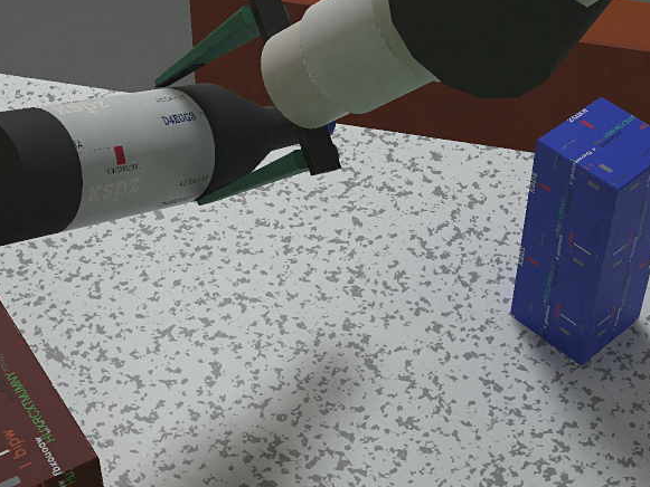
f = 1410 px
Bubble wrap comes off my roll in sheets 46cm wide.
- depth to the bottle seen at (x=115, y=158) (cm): 83
